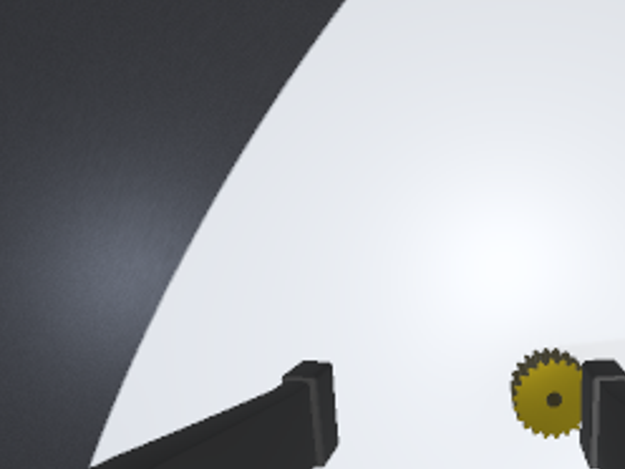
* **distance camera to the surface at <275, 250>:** 257 millimetres
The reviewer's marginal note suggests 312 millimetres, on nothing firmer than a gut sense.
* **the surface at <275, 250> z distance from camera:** 257 millimetres
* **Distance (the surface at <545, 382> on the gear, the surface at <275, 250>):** 132 millimetres
